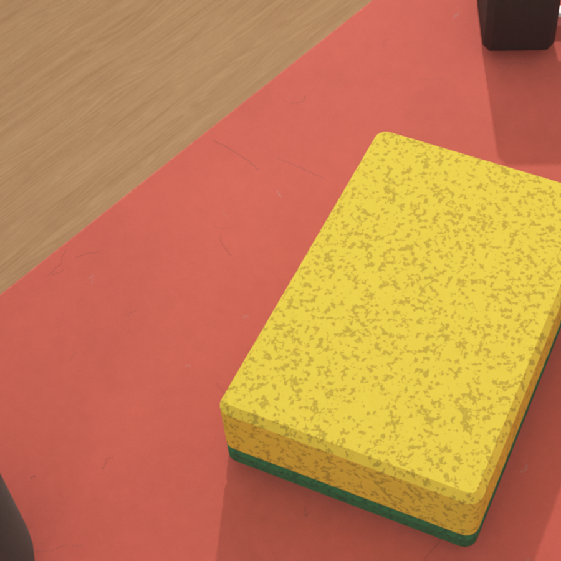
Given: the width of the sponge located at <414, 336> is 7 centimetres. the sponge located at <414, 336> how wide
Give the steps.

Real size: about 7.0 cm (as stated)
Answer: 7.0 cm
